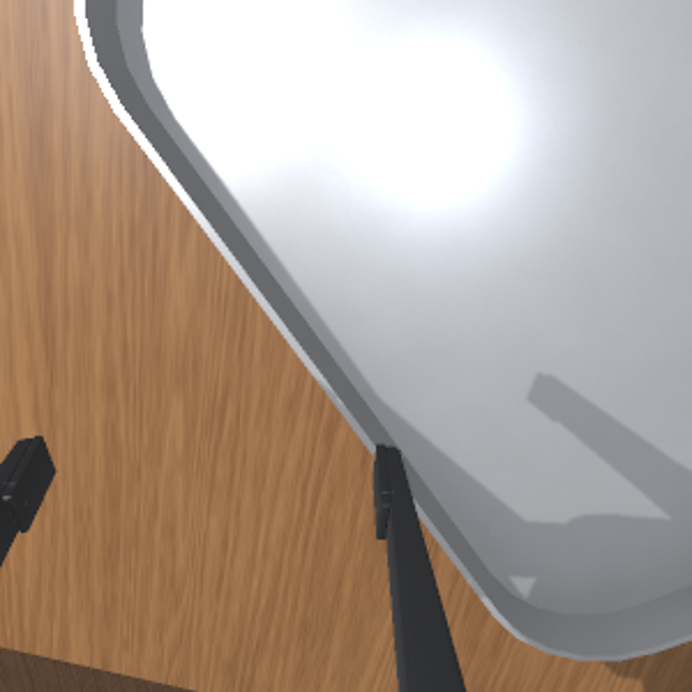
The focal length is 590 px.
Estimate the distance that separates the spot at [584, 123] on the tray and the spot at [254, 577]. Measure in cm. Around 20.8 centimetres, point to point.
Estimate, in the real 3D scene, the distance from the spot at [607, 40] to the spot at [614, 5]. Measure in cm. It comes to 0.8 centimetres.
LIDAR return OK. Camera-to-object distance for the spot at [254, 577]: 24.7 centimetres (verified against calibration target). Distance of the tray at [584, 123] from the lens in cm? Depth: 16.8 centimetres.
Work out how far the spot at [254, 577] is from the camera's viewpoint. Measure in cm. According to the information above, 24.7 centimetres.
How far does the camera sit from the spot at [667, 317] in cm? The depth is 18.7 centimetres.
